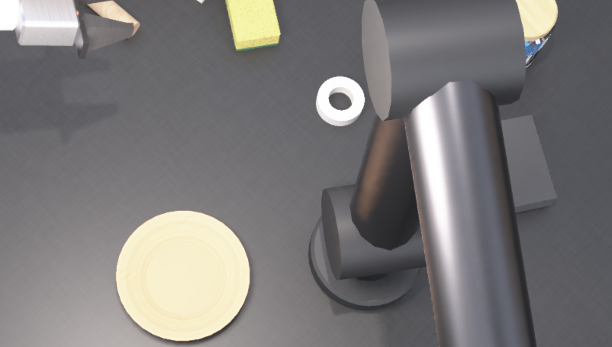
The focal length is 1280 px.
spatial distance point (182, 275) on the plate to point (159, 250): 4.1 cm
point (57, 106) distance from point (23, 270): 20.8 cm
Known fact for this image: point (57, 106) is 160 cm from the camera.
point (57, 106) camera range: 160 cm
